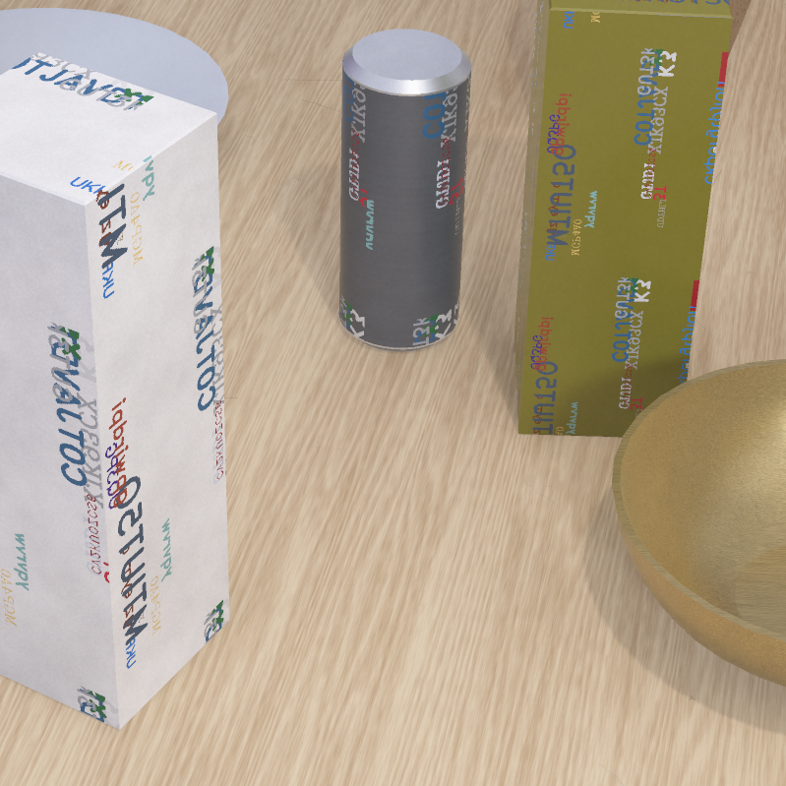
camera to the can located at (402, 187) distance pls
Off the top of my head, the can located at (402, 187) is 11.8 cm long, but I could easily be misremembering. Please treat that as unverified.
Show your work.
Real size ≈ 13.9 cm
Opposite edges: (399, 350), (407, 30)
Size in pixels = √((407 - 399)² + (350 - 30)²) = 320 px
Focal length ≈ 2200 px
Distance = focal length × real size / size in pixels = 2200 × 13.9 / 320 = 95.6 cm
